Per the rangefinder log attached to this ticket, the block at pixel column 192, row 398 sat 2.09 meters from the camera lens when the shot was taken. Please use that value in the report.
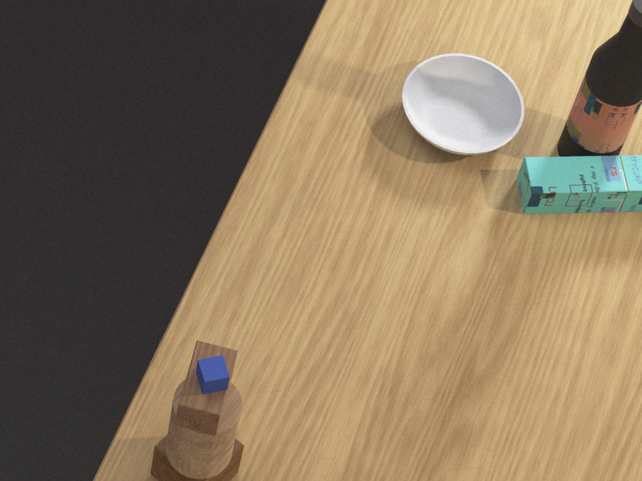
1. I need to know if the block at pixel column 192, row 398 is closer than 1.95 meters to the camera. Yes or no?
no
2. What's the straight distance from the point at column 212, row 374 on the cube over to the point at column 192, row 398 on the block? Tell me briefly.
Straight line: 0.03 meters.
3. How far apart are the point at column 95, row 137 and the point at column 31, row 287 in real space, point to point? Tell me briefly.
It comes to 0.36 meters.
